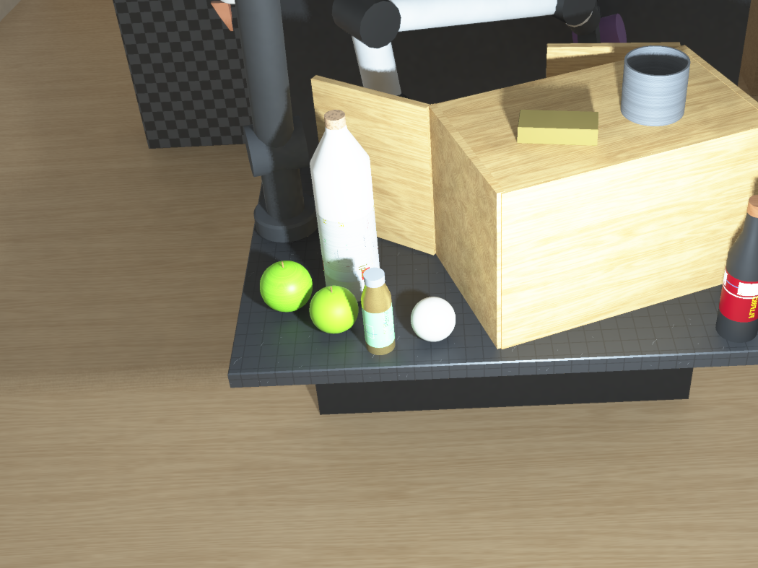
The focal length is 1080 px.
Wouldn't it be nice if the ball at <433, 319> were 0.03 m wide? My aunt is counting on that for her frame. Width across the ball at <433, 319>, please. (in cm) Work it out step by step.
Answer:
Distance ~ 157.3 cm
Edge pixels: (411, 319), (455, 319)
Size in pixels = 455 - 411 = 44 px
True size = distance * size in pixels / focal length = 157.3 * 44 / 1080 = 6.4 cm
